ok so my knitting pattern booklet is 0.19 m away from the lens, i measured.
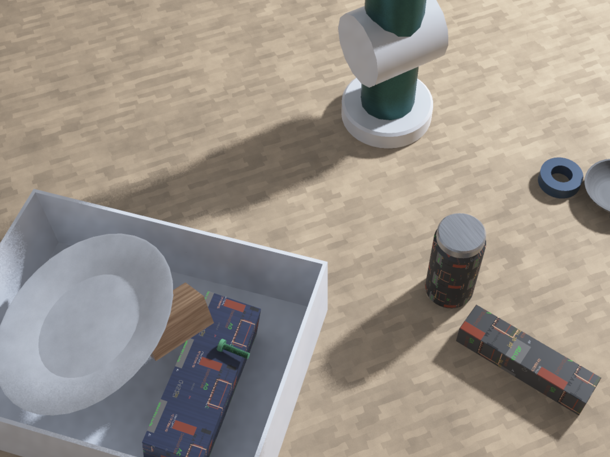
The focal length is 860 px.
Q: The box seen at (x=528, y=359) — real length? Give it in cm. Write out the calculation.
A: Distance ≈ 108.0 cm
Endpoints: (464, 321), (589, 396)
Size in the image = √((589 − 464)² + (396 − 321)²) = 146 px
Physical size = distance × size in the image ÷ focal length = 108.0 × 146 ÷ 860 = 18.3 cm
